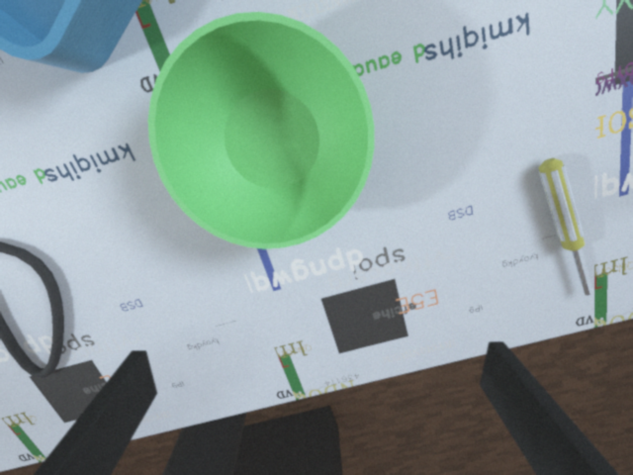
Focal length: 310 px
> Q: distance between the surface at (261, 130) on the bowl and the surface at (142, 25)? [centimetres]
7.9
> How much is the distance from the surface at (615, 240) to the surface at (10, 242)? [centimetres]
39.5
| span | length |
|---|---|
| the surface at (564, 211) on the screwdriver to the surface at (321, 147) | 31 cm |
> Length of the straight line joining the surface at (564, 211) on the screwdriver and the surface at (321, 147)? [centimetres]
31
